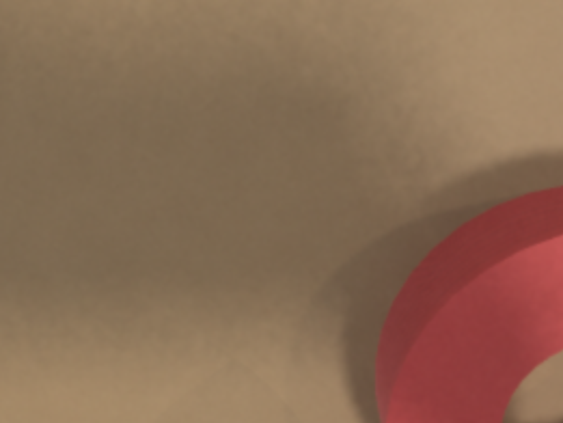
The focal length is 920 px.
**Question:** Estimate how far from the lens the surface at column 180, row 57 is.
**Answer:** 5.6 in

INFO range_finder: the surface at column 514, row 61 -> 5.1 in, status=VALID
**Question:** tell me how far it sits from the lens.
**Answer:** 5.1 in

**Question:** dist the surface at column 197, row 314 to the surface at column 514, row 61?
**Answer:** 2.3 in

